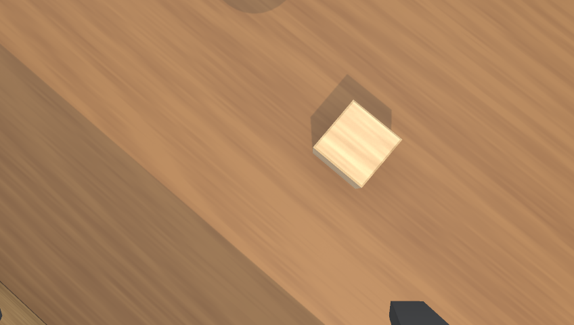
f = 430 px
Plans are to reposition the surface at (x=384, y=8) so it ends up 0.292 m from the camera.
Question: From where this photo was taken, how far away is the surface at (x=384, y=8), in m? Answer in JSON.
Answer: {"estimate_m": 0.354}

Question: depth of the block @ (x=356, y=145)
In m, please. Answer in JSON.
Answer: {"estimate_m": 0.302}

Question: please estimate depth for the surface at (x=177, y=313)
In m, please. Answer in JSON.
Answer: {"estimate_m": 0.344}

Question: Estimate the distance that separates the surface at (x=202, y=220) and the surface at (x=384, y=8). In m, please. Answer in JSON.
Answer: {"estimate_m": 0.229}

